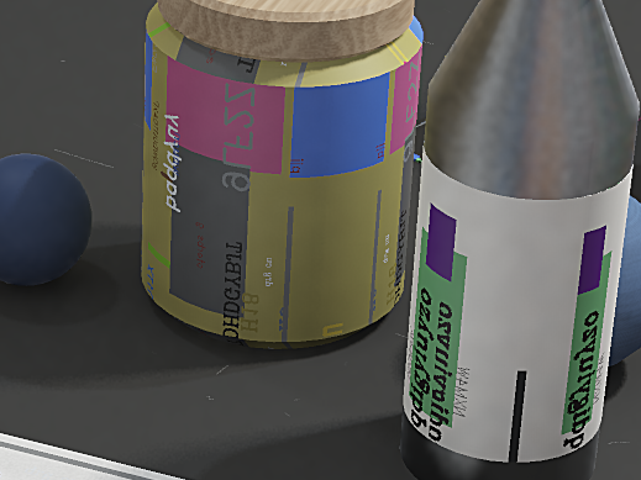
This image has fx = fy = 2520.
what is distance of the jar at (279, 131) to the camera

Roughly 701 millimeters.

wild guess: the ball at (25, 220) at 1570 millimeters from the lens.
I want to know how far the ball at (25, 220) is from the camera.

Looks like 742 millimeters.

